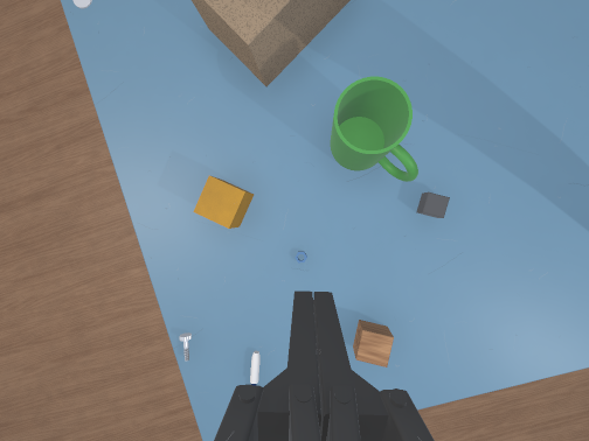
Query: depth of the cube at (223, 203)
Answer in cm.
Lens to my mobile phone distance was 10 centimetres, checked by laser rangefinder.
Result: 33 centimetres
